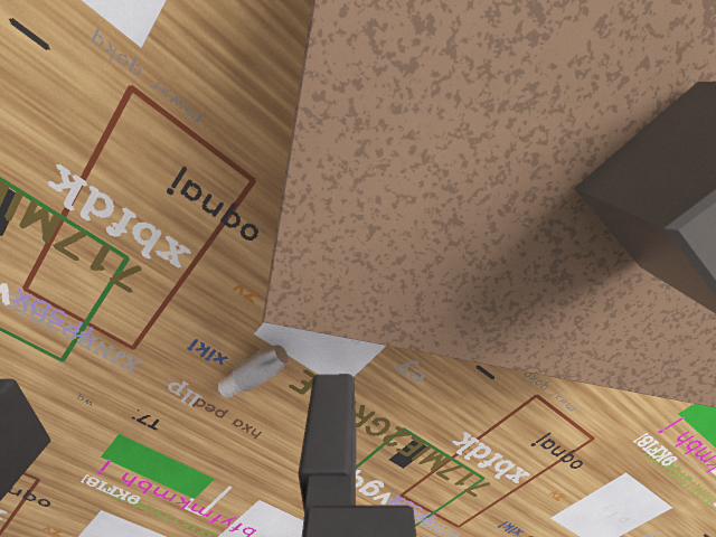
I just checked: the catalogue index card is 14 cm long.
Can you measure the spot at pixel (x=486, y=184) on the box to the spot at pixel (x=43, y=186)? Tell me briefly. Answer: Somewhere around 17.6 cm.
